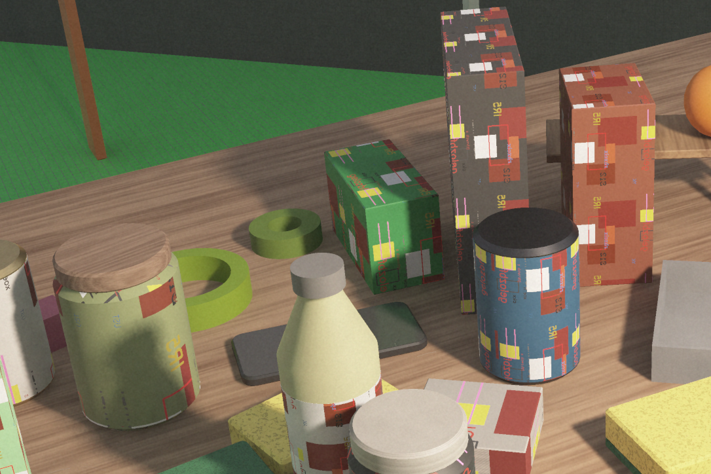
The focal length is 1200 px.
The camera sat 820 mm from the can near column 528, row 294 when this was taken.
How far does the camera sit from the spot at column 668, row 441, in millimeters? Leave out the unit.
736

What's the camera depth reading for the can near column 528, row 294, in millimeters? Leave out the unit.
820

